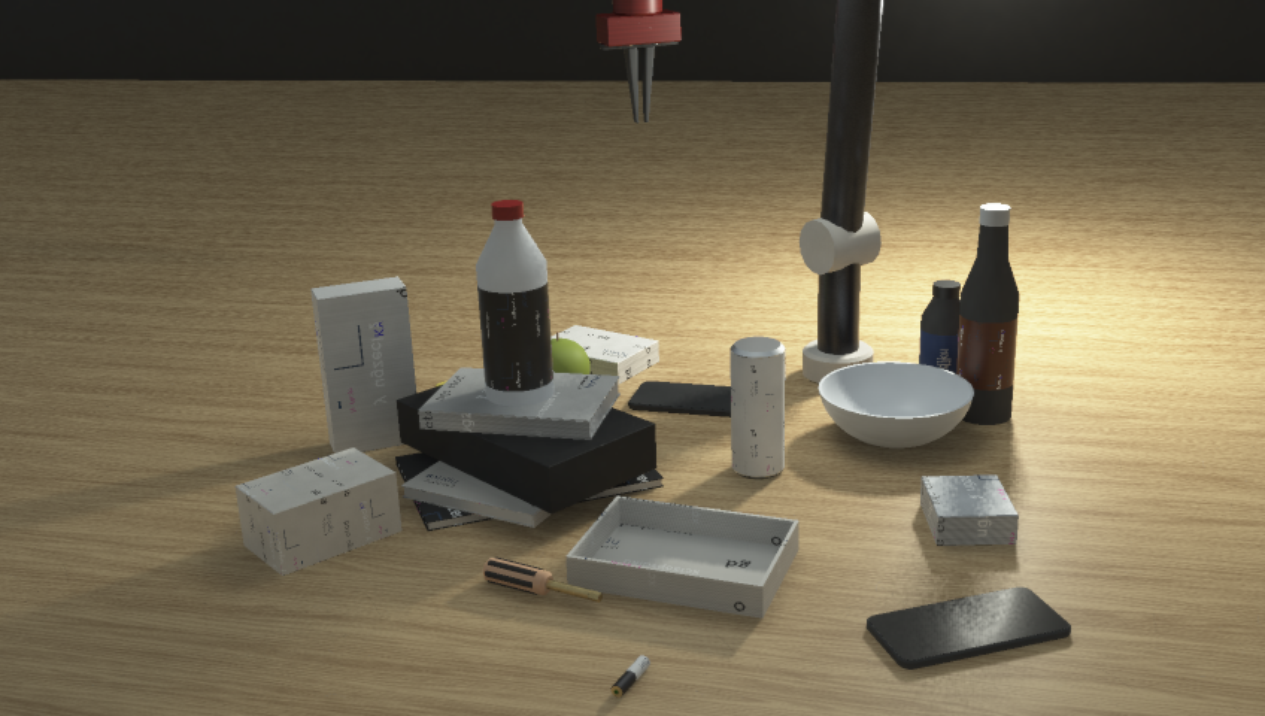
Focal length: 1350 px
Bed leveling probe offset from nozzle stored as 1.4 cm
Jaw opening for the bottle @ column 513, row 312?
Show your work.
Depth ≈ 127.1 cm
Edges: (479, 304), (548, 300)
Size in pixels = √((548 - 479)² + (304 - 300)²) = 69 px
True size = depth × size in pixels / focal length = 127.1 × 69 / 1350 = 6.5 cm
